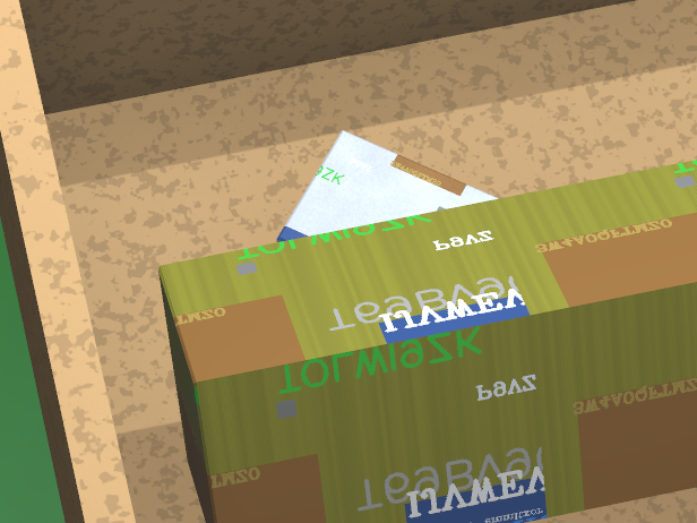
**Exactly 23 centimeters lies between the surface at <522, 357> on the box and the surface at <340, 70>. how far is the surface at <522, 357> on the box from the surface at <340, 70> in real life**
23 centimeters

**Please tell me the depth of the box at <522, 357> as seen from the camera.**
around 124.9 centimeters

